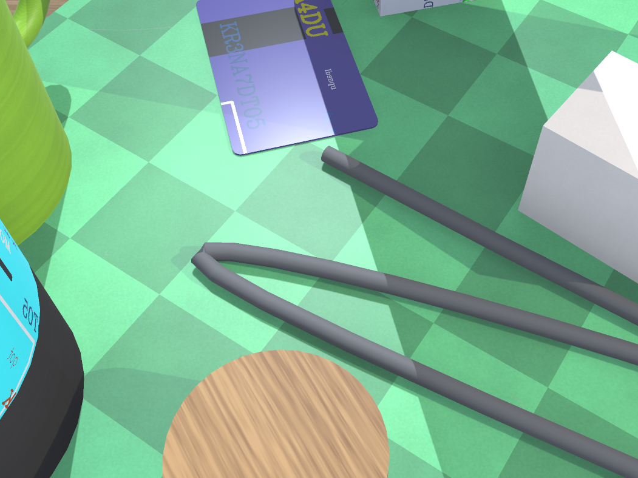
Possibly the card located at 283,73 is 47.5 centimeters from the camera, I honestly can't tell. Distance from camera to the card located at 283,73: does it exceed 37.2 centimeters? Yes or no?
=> No.
